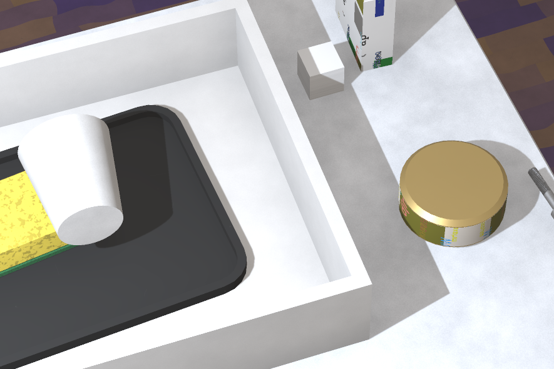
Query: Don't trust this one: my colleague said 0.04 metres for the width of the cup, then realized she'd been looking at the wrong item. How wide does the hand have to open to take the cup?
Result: 0.06 metres
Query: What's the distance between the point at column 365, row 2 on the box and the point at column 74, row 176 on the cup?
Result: 0.29 metres
